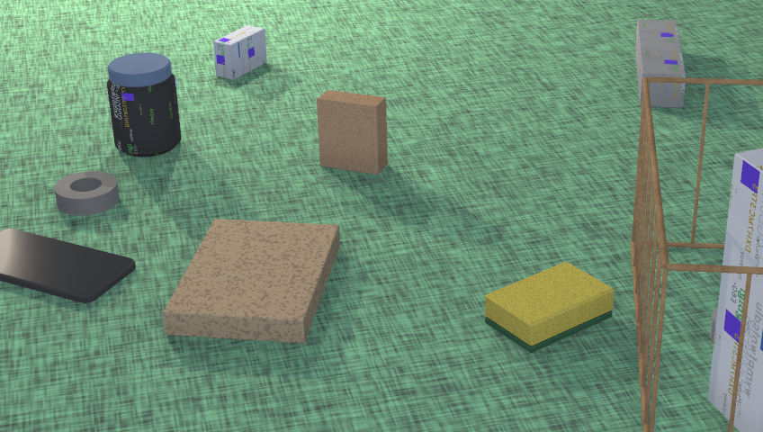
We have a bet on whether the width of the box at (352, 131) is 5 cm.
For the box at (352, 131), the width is 7 cm.
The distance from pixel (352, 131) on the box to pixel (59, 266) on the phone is 34 cm.
